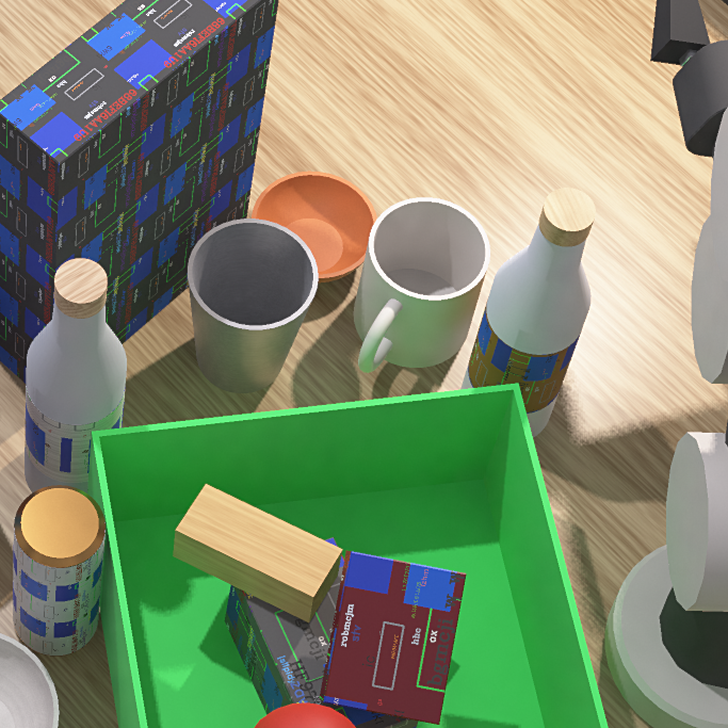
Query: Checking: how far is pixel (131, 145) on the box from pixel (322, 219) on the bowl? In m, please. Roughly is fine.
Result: 0.3
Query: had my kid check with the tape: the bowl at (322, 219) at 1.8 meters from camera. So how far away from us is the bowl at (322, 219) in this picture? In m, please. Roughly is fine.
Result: 1.8
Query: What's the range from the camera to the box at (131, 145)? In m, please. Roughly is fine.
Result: 1.5
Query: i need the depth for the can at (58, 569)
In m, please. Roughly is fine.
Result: 1.5
